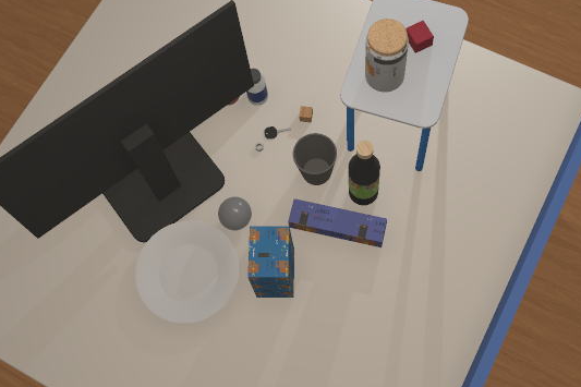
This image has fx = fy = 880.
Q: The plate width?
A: 0.2 metres
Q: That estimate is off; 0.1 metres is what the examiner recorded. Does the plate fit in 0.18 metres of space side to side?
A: yes
